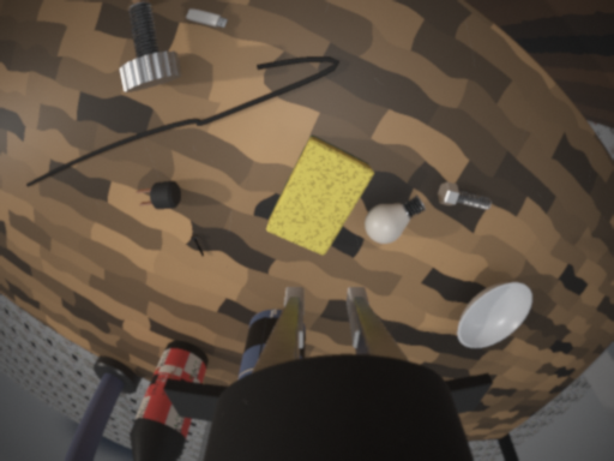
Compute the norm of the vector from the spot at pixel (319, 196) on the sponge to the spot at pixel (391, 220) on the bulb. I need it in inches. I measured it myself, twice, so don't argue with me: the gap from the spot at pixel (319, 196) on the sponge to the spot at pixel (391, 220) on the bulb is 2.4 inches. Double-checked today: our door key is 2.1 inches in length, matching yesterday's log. 2.4
